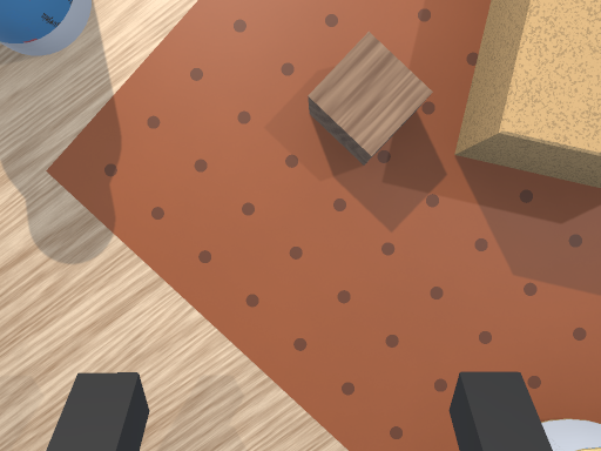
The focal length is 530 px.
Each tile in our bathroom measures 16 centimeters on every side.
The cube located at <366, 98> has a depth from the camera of 18.2 centimeters.
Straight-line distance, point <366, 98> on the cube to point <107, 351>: 14.4 centimeters.
